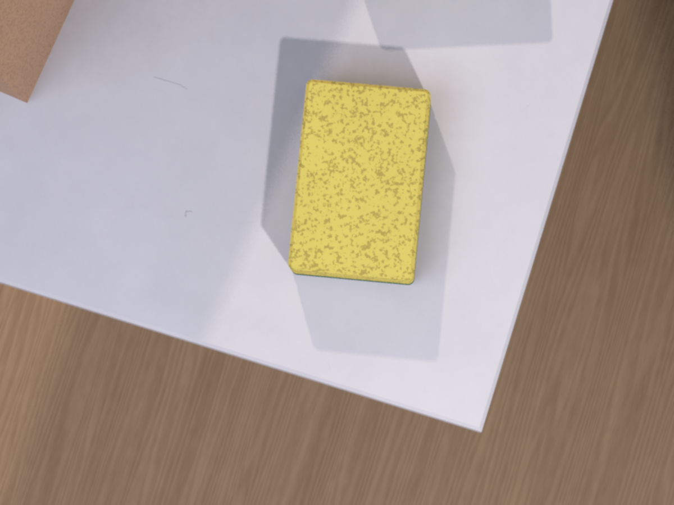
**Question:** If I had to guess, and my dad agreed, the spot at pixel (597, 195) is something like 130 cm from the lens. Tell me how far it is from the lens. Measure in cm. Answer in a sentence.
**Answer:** The distance between the lens and the spot at pixel (597, 195) is 197.5 cm.

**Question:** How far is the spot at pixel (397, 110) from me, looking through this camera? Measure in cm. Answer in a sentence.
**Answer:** The spot at pixel (397, 110) has a depth from the camera of 114.1 cm.

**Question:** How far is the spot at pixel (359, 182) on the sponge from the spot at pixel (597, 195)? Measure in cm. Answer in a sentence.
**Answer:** Going straight from the spot at pixel (359, 182) on the sponge to the spot at pixel (597, 195) covers 87.2 cm.

